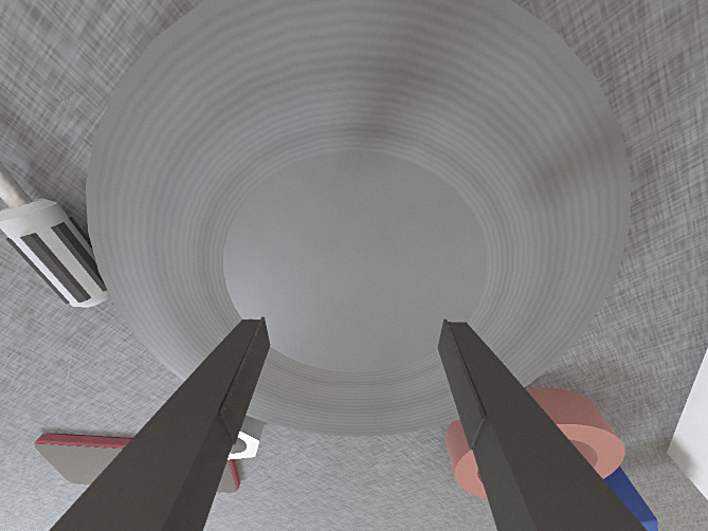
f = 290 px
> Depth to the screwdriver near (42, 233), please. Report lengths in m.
0.112 m.
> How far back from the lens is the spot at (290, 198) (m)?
0.118 m.
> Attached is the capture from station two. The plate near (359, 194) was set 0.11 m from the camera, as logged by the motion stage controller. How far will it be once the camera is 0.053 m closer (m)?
0.057 m.
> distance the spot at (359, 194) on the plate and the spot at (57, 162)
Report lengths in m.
0.116 m.
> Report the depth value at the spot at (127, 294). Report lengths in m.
0.121 m.
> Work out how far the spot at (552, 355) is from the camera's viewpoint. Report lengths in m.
0.138 m.
